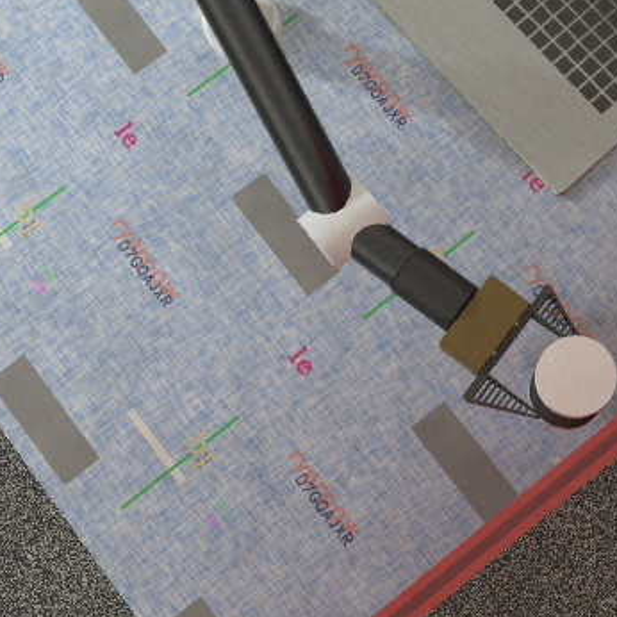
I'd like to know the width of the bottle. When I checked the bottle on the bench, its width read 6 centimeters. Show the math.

Actual size = 6.0 cm (your figure)
Answer: 6.0 cm
